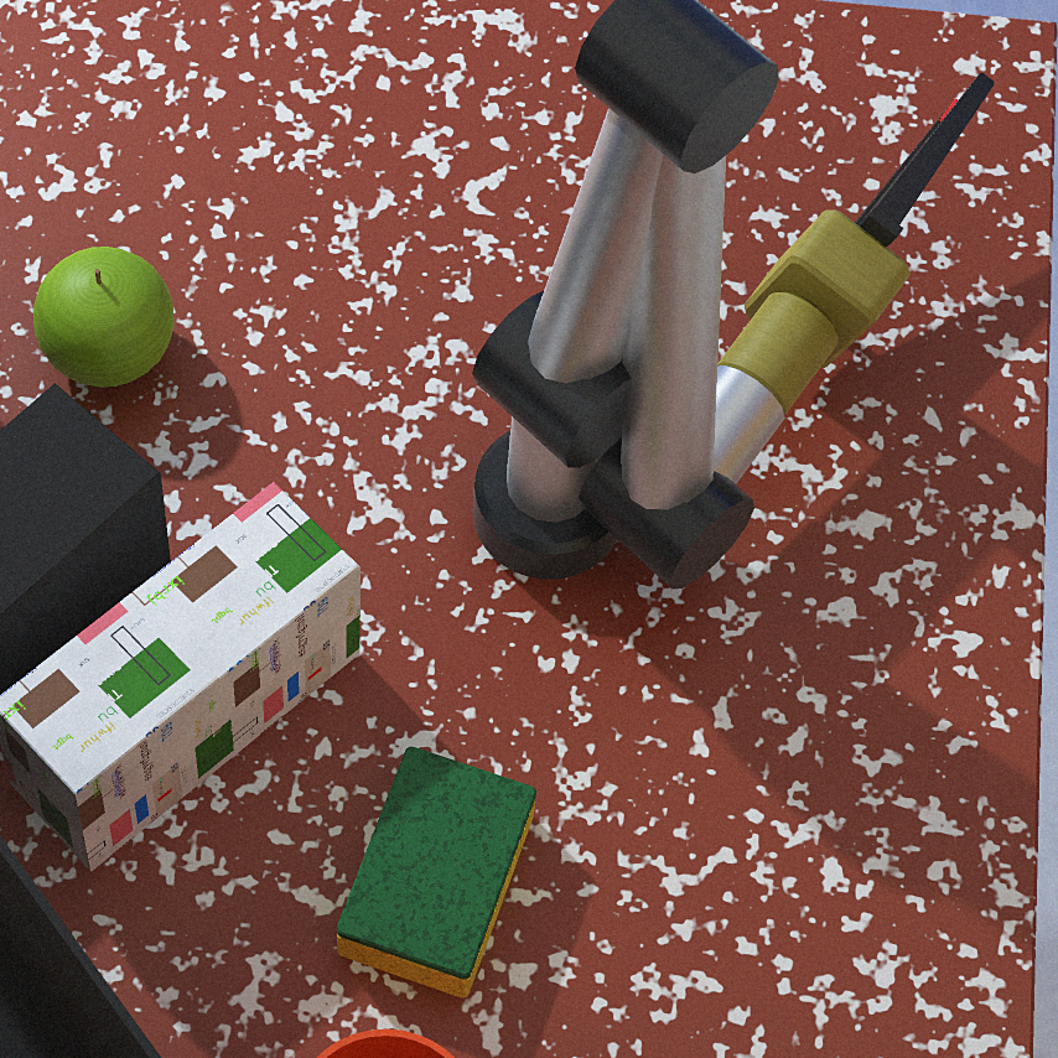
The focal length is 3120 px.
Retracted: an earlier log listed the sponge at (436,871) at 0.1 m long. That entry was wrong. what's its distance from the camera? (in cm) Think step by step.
Physical span ~ 10.4 cm
Edges: (397, 974), (473, 766)
Span in pixels = sqrt((473 - 397)**2 + (974 - 766)**2) = 221 px
Depth = focal length * physical span / span in pixels = 3120 * 10.4 / 221 = 146.8 cm
